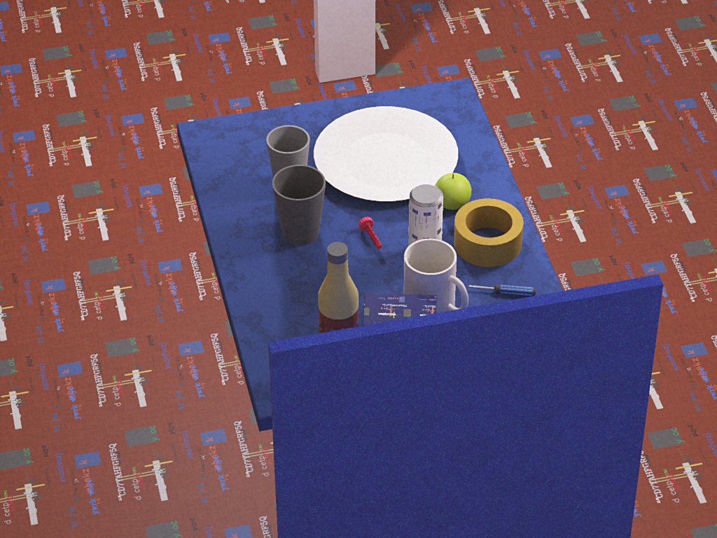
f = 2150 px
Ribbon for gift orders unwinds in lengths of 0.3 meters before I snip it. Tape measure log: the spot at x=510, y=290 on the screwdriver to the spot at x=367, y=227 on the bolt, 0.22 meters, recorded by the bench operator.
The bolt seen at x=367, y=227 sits 2.9 meters from the camera.
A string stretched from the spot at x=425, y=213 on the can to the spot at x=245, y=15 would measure 1.56 meters.
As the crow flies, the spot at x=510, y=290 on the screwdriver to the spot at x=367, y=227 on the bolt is 0.22 meters.
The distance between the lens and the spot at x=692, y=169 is 3.92 meters.
